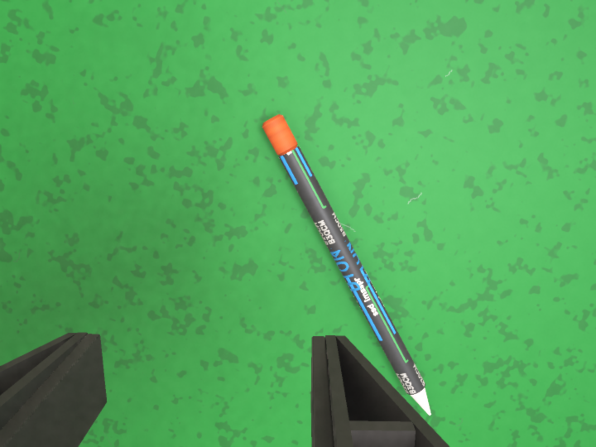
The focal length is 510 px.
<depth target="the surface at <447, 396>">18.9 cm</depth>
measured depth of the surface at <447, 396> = 18.9 cm
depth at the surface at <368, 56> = 16.5 cm
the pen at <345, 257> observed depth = 17 cm
